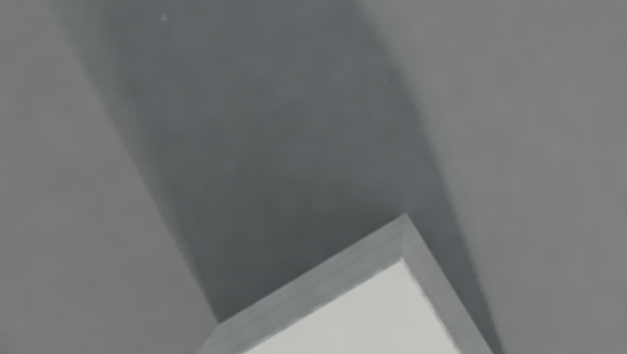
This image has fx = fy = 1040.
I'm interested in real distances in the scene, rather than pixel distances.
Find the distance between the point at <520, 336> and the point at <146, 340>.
Straight line: 8.9 centimeters.

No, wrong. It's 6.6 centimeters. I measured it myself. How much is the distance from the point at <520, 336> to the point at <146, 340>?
6.6 centimeters, going by the figure you gave.

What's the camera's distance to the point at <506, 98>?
The camera is 17.4 centimeters from the point at <506, 98>.

